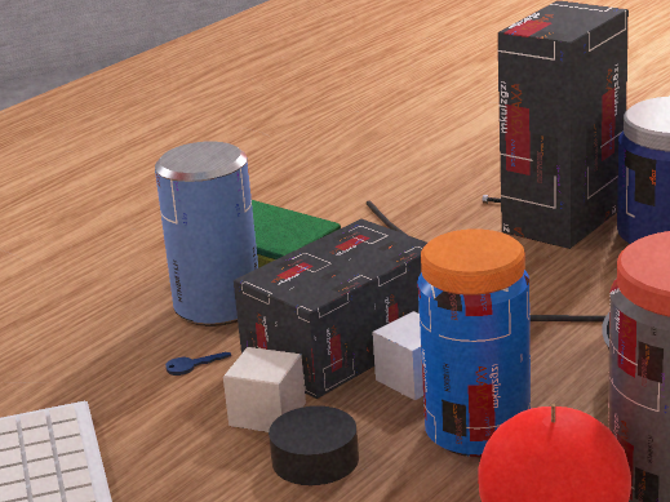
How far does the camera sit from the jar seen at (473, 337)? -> 0.828 meters
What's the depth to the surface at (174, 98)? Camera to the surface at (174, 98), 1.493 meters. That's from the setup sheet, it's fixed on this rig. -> 1.493 meters
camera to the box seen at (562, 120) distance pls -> 1.072 meters
